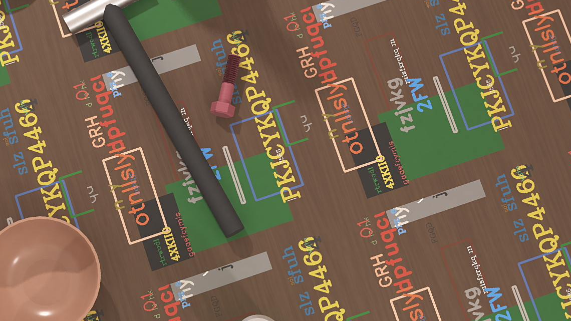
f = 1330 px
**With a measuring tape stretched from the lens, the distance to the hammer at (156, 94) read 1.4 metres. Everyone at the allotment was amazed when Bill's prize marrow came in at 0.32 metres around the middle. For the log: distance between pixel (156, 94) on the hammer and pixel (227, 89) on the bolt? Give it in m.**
0.07 metres

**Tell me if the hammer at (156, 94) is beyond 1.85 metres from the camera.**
no

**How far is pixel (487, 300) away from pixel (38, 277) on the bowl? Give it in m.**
0.46 metres

